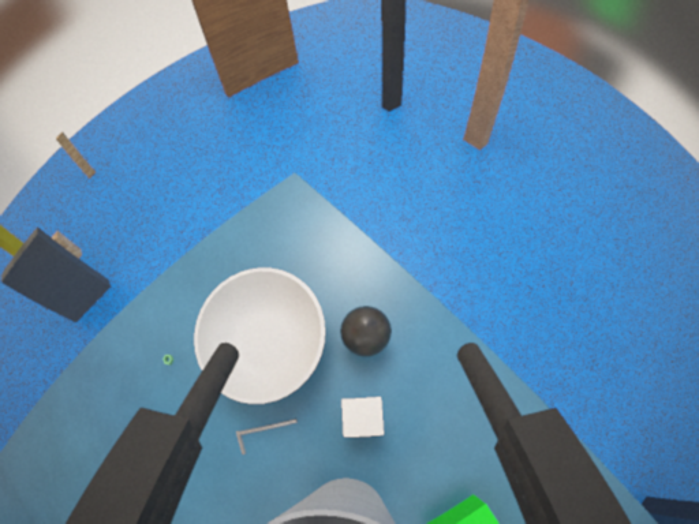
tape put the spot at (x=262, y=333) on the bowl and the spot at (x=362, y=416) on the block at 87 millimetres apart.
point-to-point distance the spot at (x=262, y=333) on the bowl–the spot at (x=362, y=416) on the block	87 millimetres
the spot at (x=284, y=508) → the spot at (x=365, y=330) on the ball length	129 millimetres
